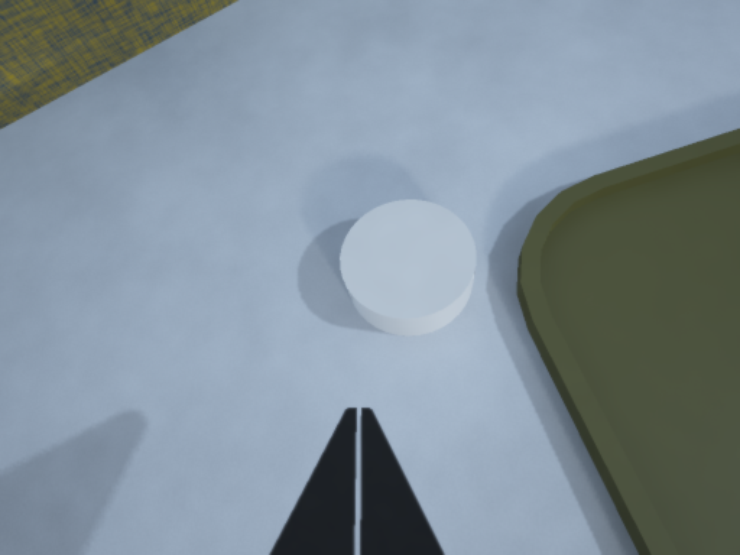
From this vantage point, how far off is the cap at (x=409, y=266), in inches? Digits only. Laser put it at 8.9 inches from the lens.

8.9

